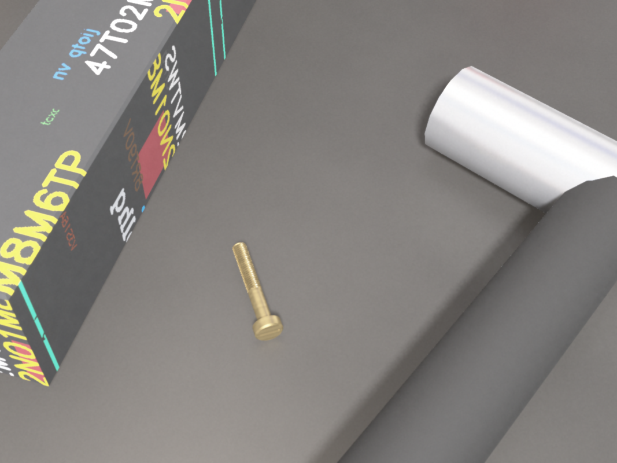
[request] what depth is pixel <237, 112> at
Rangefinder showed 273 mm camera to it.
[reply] The camera is 273 mm from pixel <237, 112>.
